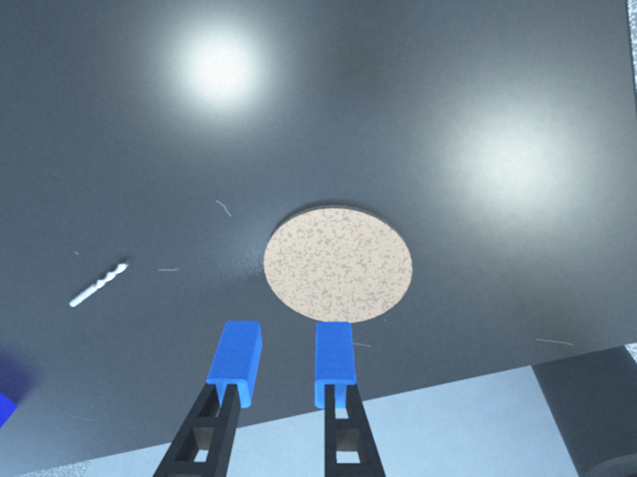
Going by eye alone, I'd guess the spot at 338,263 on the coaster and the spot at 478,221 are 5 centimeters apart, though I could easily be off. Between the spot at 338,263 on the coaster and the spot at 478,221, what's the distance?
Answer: approximately 8 centimeters
